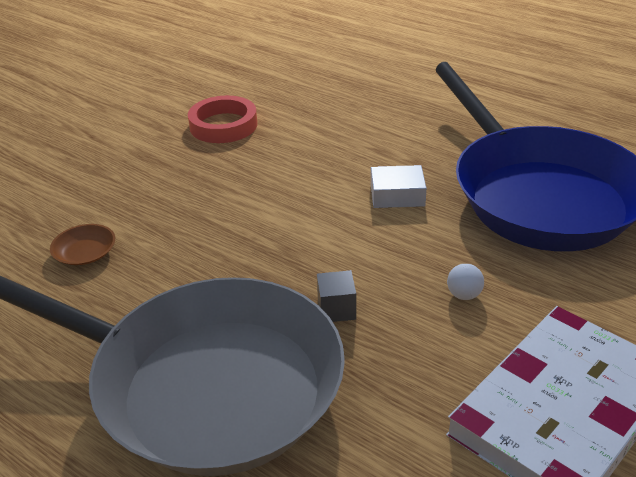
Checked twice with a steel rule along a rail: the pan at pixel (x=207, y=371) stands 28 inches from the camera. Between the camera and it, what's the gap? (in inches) 28 inches
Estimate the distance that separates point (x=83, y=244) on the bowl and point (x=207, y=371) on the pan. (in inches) Roughly 9.9 inches
